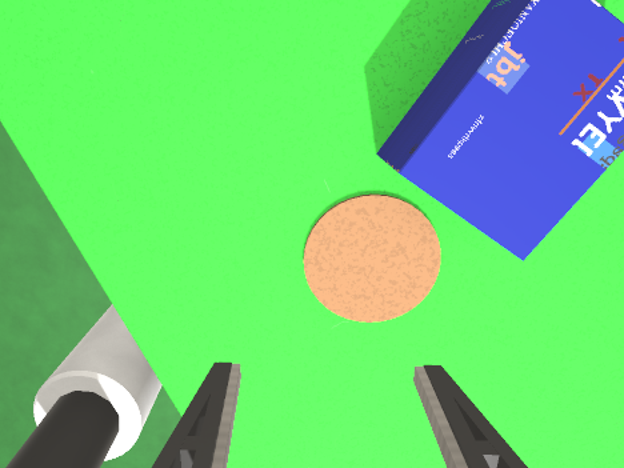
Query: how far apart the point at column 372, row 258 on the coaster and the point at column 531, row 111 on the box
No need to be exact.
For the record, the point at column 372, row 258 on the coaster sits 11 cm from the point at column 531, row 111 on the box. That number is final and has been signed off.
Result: 11 cm
